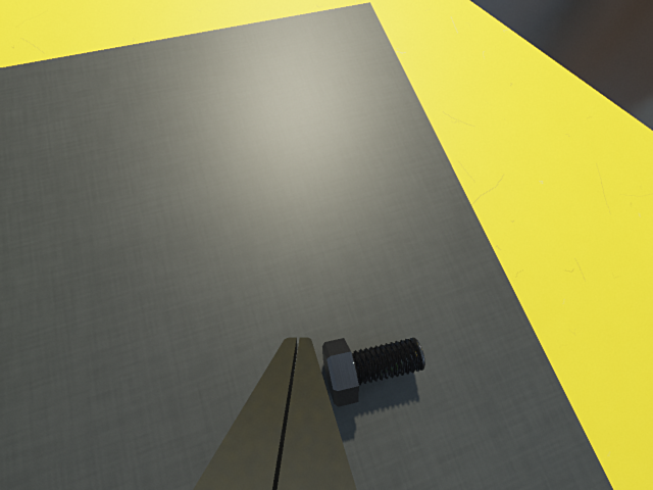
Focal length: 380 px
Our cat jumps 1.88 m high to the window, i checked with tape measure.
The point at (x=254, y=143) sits 0.28 m from the camera.
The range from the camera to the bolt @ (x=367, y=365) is 0.211 m.
